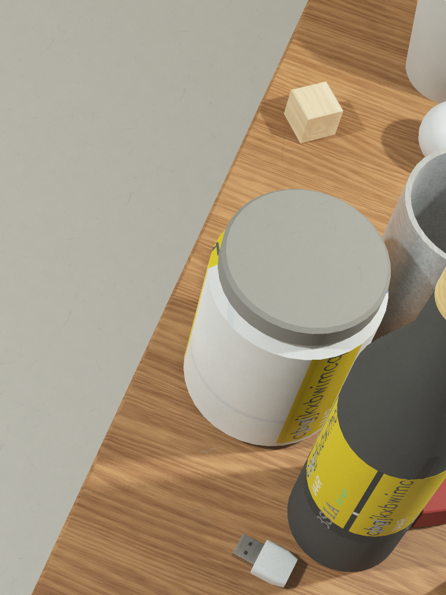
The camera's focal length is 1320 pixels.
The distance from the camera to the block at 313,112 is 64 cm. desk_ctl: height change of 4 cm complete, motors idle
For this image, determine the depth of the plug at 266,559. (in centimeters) About 52.8 centimetres
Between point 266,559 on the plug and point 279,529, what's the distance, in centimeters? About 1.9 centimetres
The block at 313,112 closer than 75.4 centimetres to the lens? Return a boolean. True
